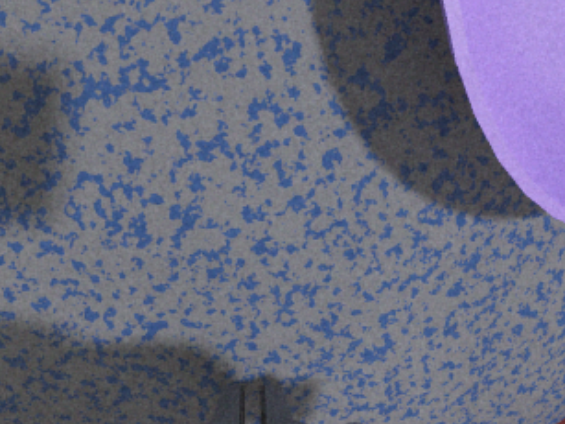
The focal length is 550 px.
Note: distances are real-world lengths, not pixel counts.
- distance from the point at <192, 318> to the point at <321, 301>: 1.4 inches
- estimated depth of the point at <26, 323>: 5.2 inches
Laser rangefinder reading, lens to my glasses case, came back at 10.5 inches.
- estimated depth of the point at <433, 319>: 6.3 inches
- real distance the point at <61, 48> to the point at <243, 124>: 1.7 inches
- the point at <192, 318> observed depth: 5.6 inches
